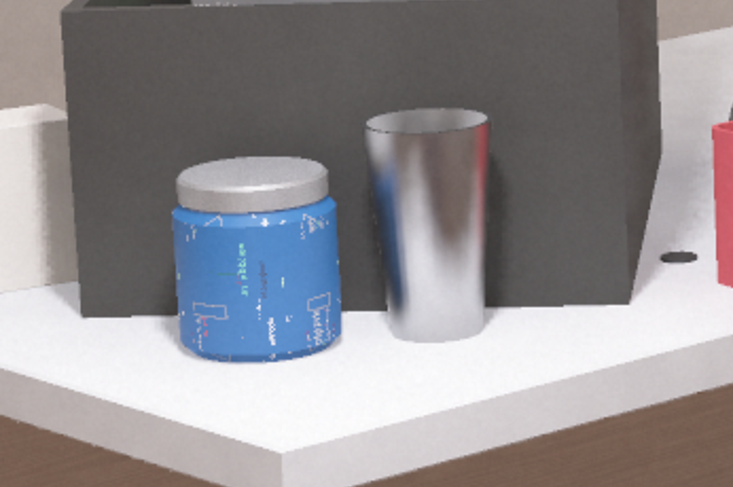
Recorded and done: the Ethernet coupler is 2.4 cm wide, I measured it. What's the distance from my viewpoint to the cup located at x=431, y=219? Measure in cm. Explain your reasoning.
Physical size: about 5.8 cm
Opposite edges: (376, 225), (486, 225)
Size in the image = 486 - 376 = 110 px
Focal length: about 4220 px
Distance = focal length * physical size / size in the image = 4220 * 5.8 / 110 = 222.5 cm
